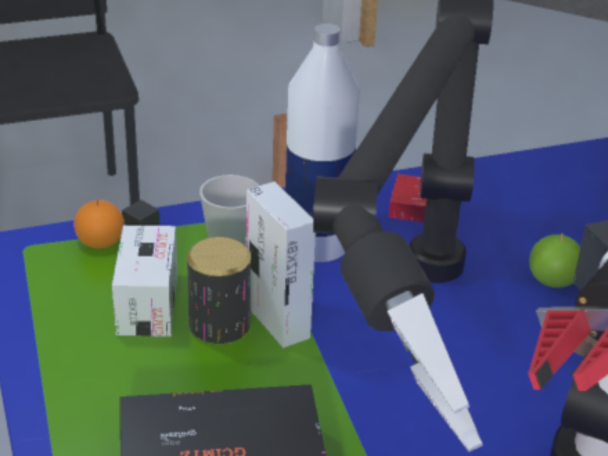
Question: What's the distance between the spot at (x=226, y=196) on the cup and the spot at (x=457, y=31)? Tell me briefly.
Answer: Around 0.4 metres, point to point.

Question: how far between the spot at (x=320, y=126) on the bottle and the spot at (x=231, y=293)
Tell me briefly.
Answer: That's roughly 0.23 metres.

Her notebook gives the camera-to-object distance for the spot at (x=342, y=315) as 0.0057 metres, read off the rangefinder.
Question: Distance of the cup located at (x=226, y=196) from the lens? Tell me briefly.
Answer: It's about 1.51 metres away.

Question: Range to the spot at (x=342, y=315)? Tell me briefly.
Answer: That 0.0057 metres doesn't fit this picture. I'd estimate 1.4 metres.

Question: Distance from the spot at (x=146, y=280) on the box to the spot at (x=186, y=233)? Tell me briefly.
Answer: Straight line: 0.22 metres.

